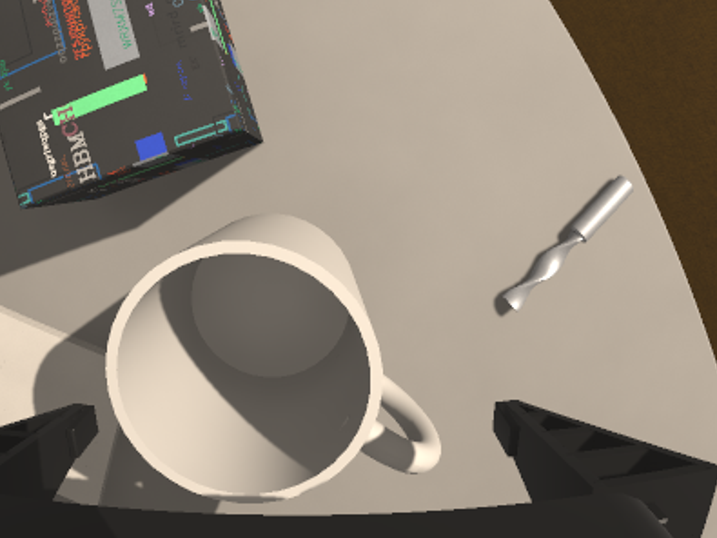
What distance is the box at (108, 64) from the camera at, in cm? The camera sees the box at (108, 64) at a depth of 15.4 cm.
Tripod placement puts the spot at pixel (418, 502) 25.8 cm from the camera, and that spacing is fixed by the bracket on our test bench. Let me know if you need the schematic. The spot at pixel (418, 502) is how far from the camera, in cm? The depth at the spot at pixel (418, 502) is 25.8 cm.
